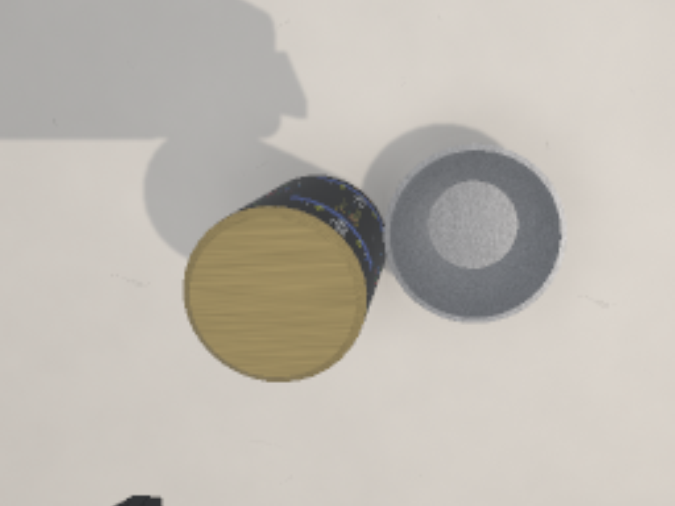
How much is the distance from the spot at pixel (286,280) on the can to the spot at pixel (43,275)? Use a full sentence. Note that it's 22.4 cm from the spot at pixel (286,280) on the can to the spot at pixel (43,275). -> Measured in 3D, the distance from the spot at pixel (286,280) on the can to the spot at pixel (43,275) is 22.4 cm.
